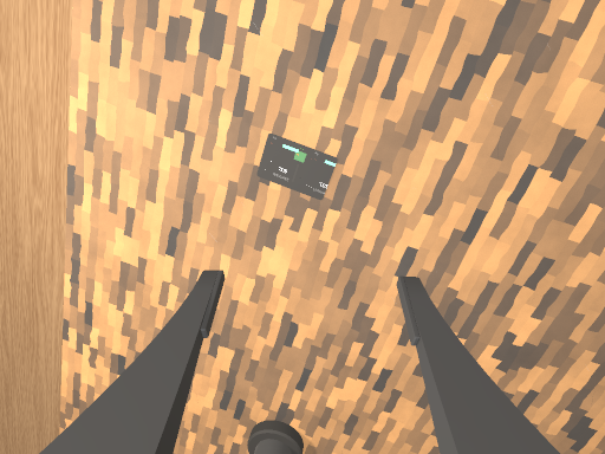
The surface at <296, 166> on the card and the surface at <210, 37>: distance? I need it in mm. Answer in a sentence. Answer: I get 167 millimetres.
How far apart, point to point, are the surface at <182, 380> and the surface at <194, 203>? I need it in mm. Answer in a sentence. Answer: They're about 351 millimetres apart.
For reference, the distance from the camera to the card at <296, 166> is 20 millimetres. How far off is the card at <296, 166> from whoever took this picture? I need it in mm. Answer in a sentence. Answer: 20 millimetres can't be right. It looks like about 379 millimetres.
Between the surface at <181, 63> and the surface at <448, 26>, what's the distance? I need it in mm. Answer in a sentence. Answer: My estimate is 285 millimetres.
